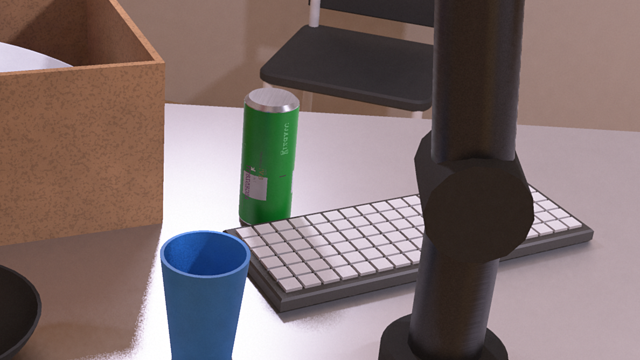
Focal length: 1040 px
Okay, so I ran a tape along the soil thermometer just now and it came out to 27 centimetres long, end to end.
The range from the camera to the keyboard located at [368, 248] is 100 centimetres.
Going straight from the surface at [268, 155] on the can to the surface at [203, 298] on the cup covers 24 centimetres.
